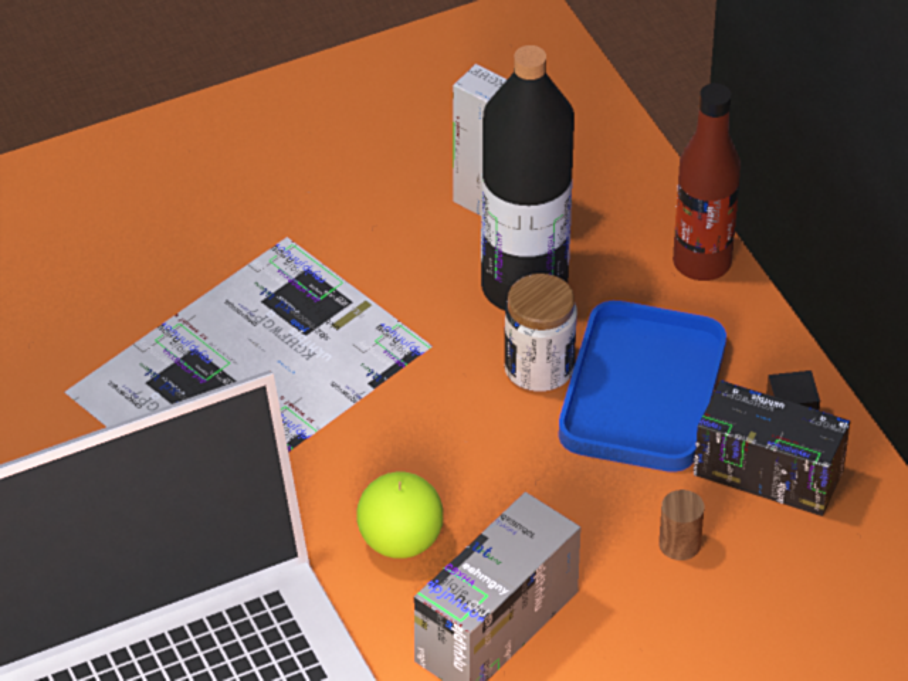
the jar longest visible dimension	12 centimetres.
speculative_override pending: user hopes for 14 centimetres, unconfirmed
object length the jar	12 centimetres.
